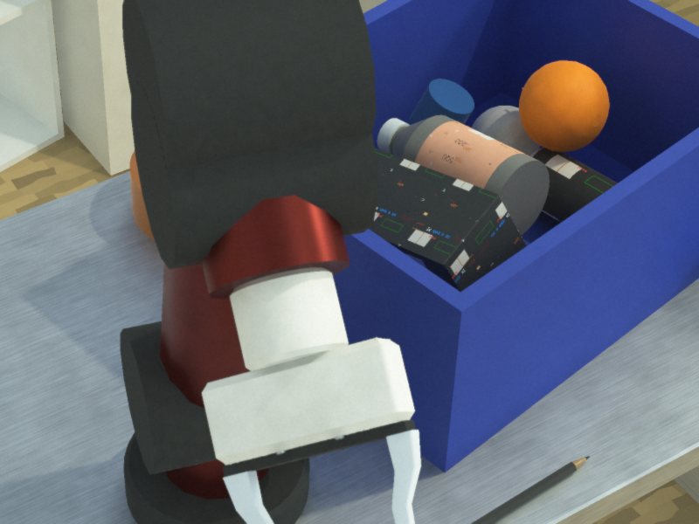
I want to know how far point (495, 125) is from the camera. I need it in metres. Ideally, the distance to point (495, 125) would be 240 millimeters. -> 1.553 m
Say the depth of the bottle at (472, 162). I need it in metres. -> 1.394 m
